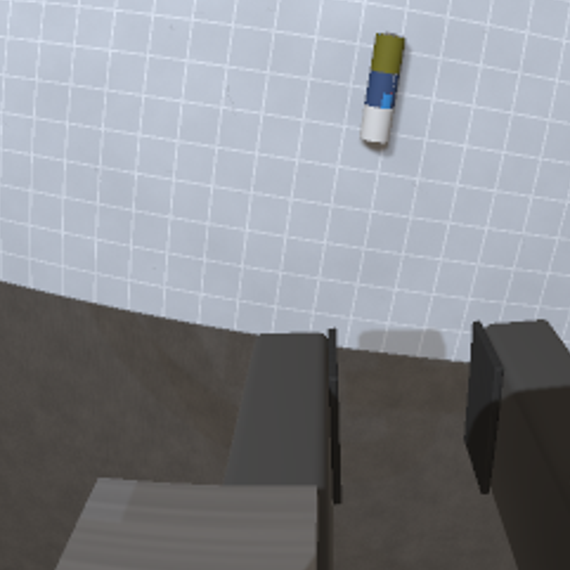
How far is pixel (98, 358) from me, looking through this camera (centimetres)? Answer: 123 cm
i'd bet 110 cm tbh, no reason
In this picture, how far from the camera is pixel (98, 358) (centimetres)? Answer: 123 cm
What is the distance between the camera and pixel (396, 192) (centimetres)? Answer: 40 cm
